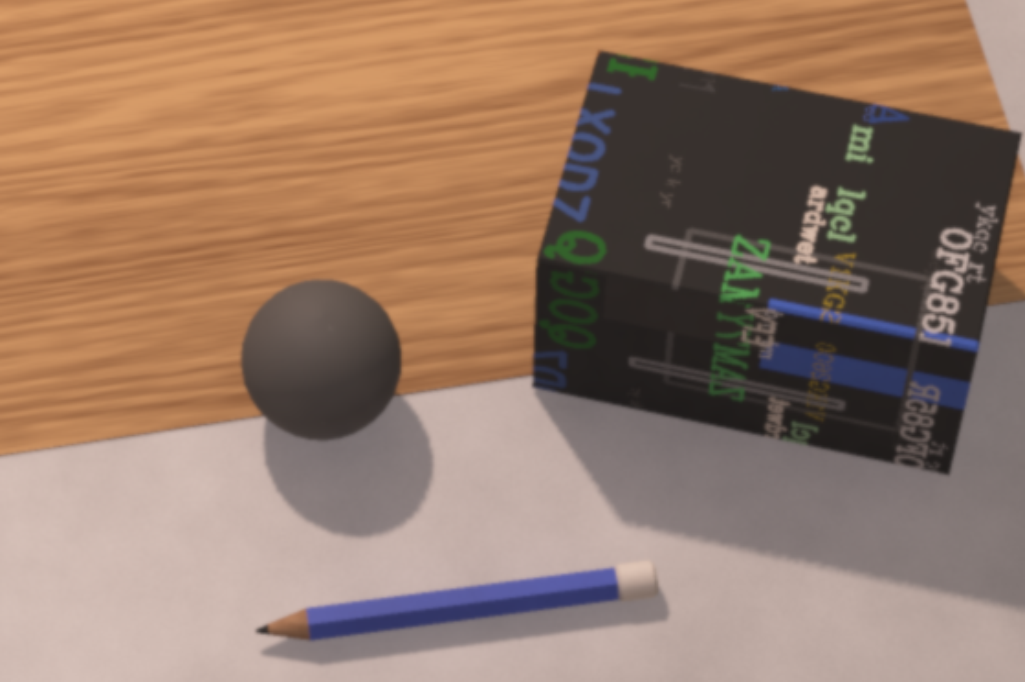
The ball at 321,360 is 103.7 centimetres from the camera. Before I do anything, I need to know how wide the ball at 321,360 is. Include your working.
Distance ~ 103.7 cm, as given
Edge pixels: (241, 359), (400, 359)
Span in pixels = 400 - 241 = 159 px
Focal length ~ 3330 px
Real span = distance * span in pixels / focal length = 103.7 * 159 / 3330 = 5.0 cm
